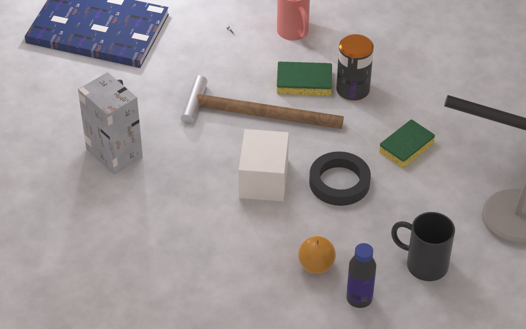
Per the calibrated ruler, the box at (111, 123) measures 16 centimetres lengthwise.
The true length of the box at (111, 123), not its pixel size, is 16 centimetres.
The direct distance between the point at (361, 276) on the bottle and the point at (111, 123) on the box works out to 46 centimetres.
